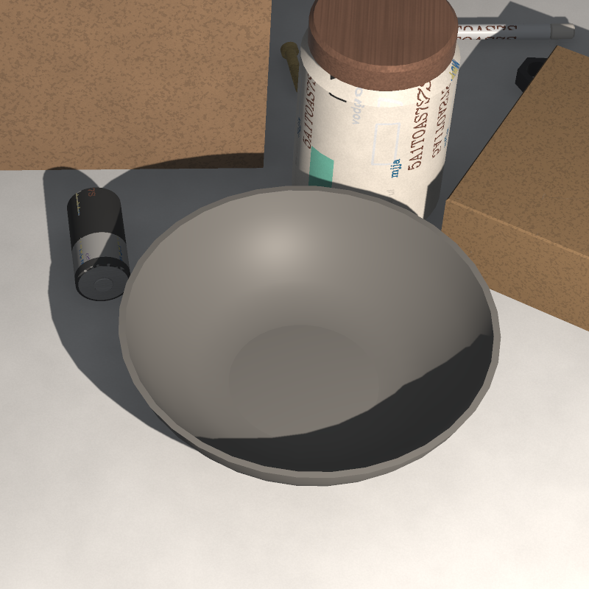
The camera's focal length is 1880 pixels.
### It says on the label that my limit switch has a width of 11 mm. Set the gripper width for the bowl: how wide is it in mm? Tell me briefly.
Around 163 mm across.

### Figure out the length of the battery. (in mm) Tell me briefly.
56 mm, roughly.

